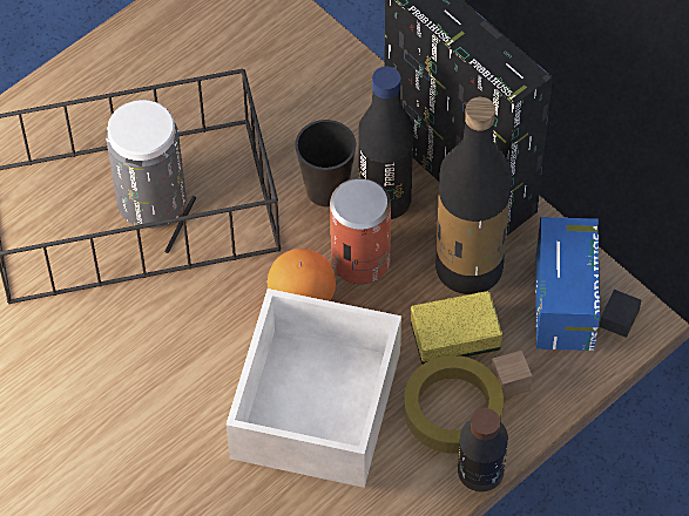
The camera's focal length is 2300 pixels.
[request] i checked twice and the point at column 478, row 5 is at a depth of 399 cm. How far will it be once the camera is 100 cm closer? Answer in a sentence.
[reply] That comes to 299 cm.
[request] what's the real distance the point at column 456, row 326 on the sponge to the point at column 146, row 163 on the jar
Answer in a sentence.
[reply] It comes to 47 cm.
